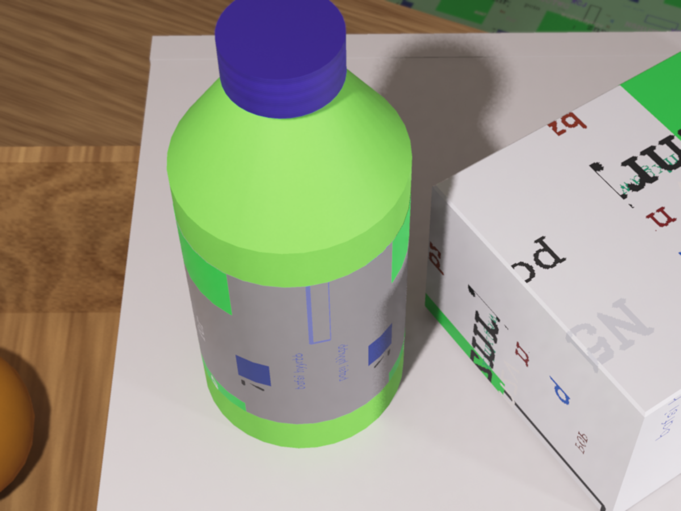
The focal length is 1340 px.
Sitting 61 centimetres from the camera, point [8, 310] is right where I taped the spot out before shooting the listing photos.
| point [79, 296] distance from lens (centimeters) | 60 |
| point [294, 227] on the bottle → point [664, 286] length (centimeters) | 11 |
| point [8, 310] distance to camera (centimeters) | 61 |
